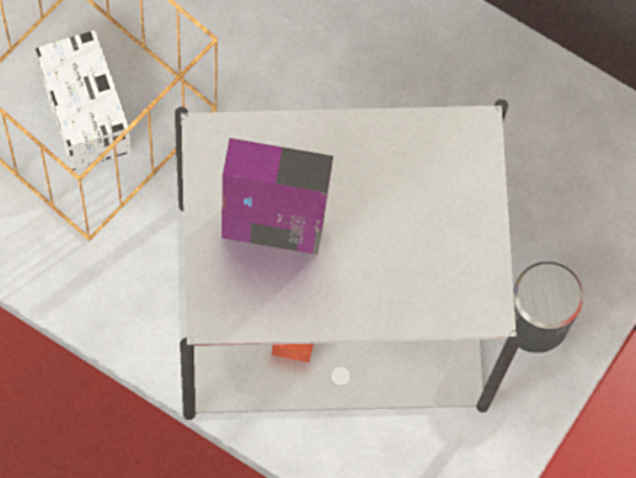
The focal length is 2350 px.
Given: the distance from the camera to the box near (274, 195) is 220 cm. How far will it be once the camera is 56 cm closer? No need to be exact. 164 cm
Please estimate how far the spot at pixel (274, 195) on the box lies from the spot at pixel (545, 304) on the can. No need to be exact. approx. 46 cm
